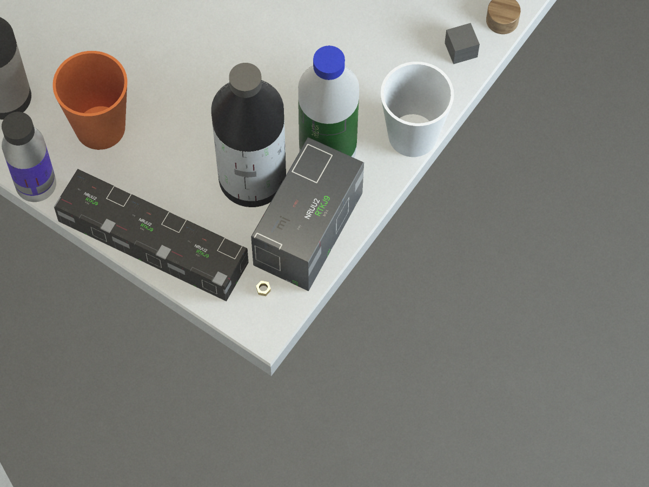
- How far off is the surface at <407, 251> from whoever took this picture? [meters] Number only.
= 2.65
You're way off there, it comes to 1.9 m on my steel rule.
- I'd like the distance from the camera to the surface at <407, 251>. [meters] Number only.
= 1.9
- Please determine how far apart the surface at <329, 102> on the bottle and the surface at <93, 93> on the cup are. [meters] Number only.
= 0.2
